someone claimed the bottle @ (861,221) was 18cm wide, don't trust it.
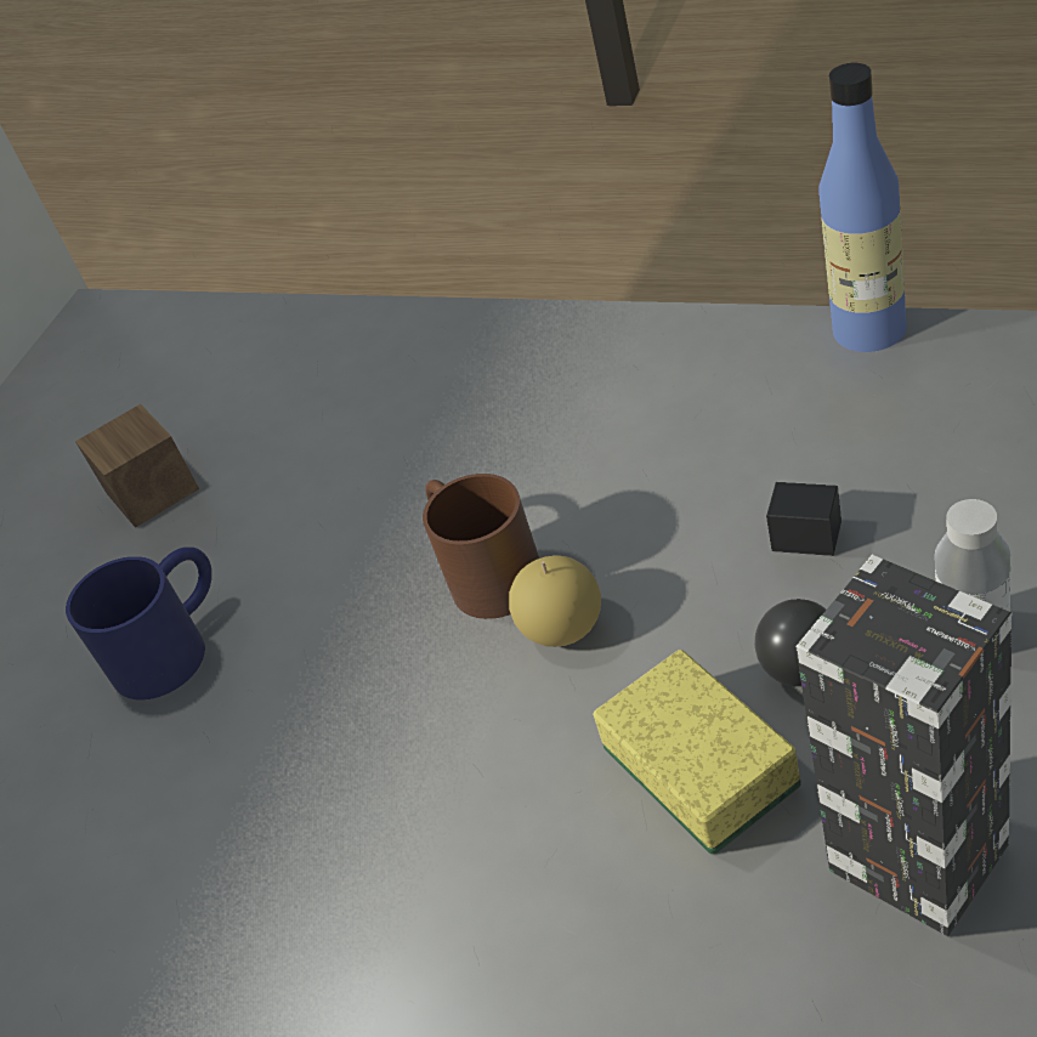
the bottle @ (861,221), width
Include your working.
Distance from the camera ≈ 110.6 cm
Endpoints: (822, 211), (899, 203)
Size in pixels = √((899 − 822)² + (211 − 203)²) = 77 px
Focal length ≈ 1480 px
True size = distance from the camera × size in pixels ÷ focal length = 110.6 × 77 ÷ 1480 = 5.8 cm
